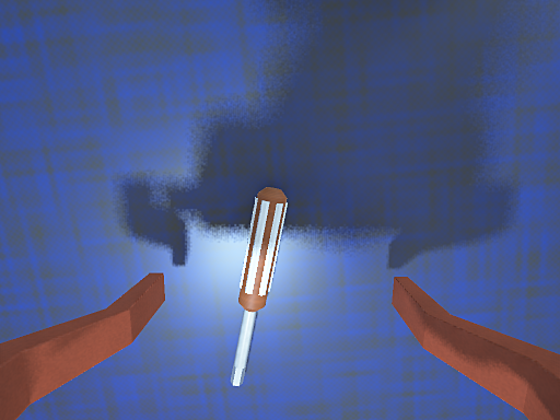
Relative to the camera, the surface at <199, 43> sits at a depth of 132mm.
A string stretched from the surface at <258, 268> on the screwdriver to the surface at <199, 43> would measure 98mm.
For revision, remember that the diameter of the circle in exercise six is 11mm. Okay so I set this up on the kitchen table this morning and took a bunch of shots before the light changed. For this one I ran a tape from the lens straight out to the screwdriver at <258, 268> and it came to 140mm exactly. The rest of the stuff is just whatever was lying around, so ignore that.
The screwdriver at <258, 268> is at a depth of 140mm.
